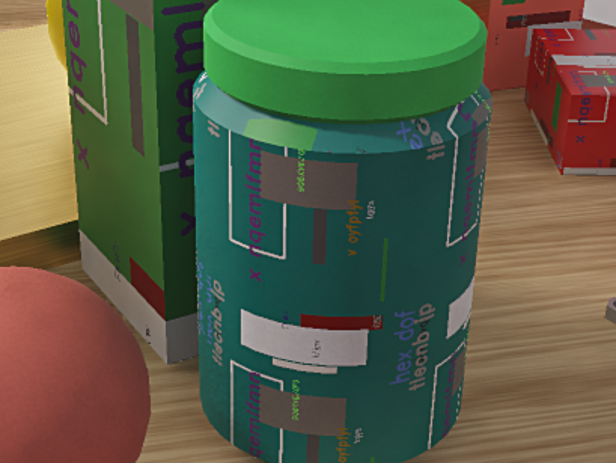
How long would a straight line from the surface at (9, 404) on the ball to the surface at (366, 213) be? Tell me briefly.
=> Around 9.2 cm.
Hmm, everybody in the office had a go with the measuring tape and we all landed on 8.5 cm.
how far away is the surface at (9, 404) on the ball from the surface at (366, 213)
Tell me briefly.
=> 8.5 cm
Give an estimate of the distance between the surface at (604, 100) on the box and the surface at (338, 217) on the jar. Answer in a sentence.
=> I get 21.9 cm.
